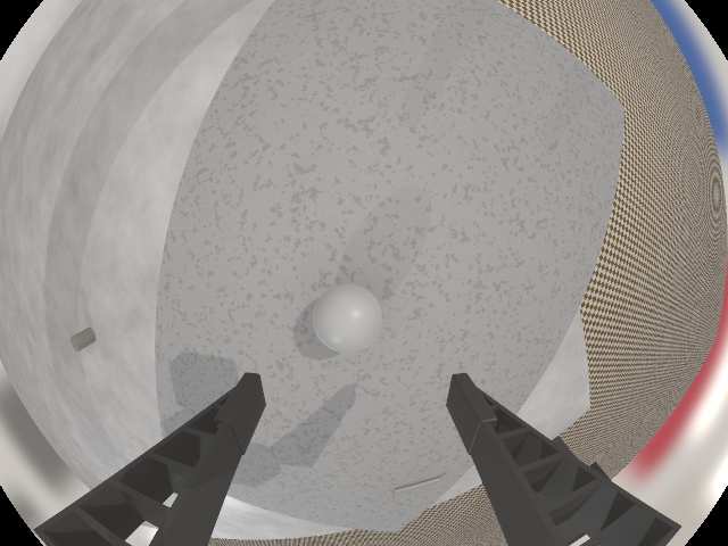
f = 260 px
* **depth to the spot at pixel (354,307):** 0.131m
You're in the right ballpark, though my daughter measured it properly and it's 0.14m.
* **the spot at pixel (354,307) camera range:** 0.14m
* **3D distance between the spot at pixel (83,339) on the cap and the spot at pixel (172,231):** 0.191m
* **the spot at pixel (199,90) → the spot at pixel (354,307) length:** 0.202m
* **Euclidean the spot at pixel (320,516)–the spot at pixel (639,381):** 2.692m
